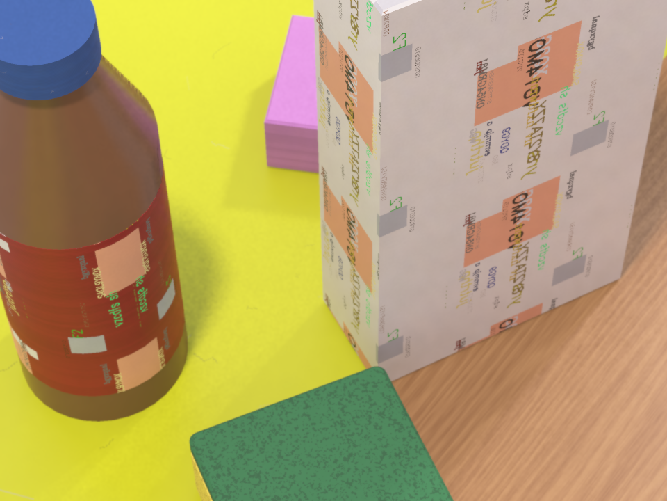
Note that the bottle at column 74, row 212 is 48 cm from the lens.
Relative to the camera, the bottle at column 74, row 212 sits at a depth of 48 cm.
